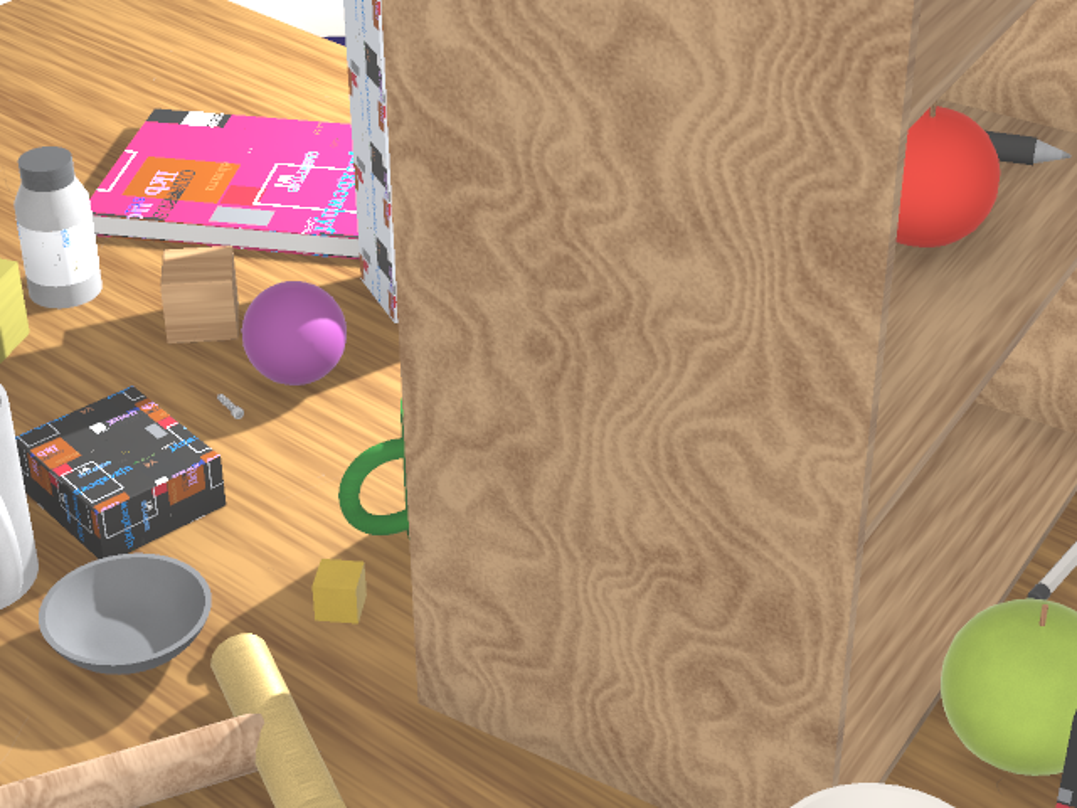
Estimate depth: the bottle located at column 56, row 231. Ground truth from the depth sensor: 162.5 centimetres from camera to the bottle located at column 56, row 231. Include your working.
Distance from the camera ~ 162.5 cm (your figure)
Answer: 162.5 cm
